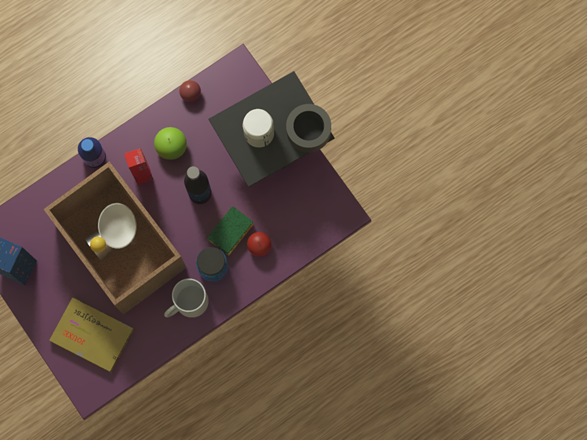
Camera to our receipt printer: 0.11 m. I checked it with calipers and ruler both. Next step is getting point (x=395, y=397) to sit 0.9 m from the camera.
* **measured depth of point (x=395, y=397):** 4.3 m
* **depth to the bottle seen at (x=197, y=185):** 3.5 m
